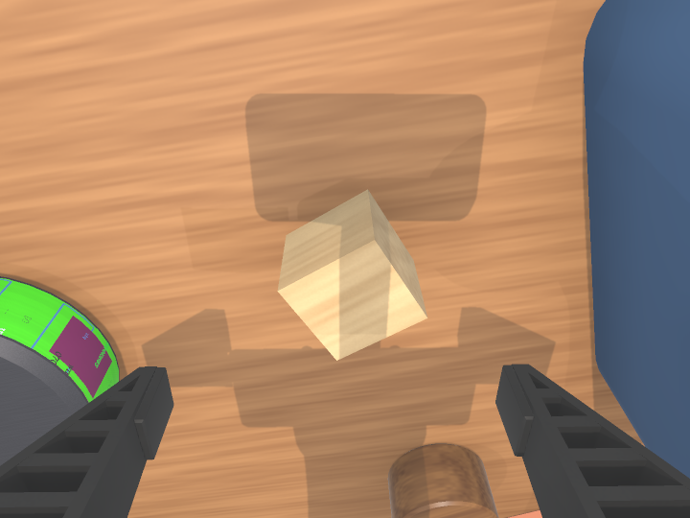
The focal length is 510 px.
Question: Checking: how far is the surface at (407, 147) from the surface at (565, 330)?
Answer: around 106 mm

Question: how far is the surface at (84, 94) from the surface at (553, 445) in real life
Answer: around 161 mm

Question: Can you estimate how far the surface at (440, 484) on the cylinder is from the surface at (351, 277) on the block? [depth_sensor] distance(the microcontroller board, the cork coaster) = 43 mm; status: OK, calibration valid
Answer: around 128 mm

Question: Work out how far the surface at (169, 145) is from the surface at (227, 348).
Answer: around 88 mm

